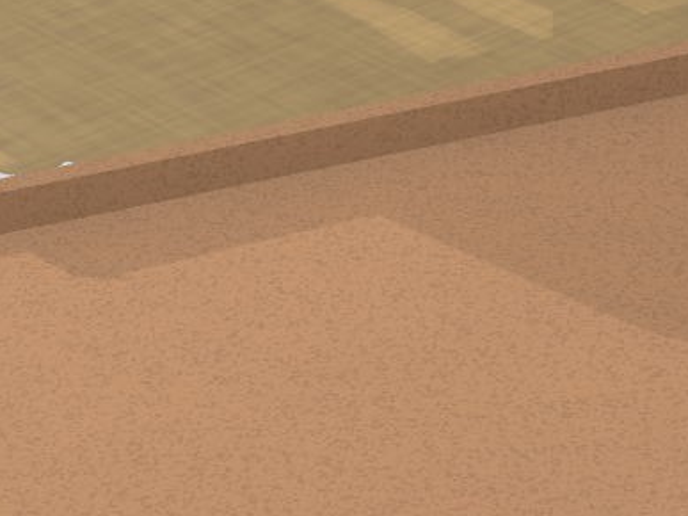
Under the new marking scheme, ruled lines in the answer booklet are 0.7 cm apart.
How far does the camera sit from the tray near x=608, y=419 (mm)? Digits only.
603
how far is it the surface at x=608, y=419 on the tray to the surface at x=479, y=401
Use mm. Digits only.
25
